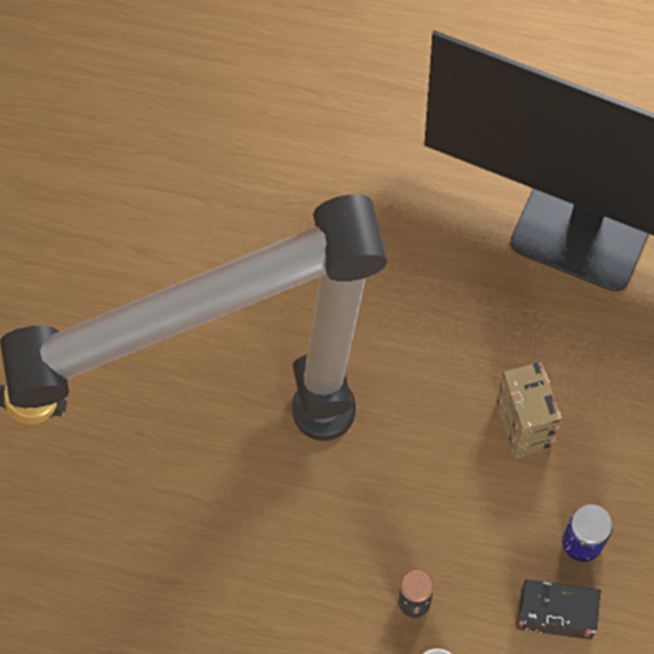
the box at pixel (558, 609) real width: 0.08 metres
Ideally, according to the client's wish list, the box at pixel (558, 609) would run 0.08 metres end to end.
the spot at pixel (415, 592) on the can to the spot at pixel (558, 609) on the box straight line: 0.23 metres
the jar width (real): 0.06 metres
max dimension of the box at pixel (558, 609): 0.12 metres
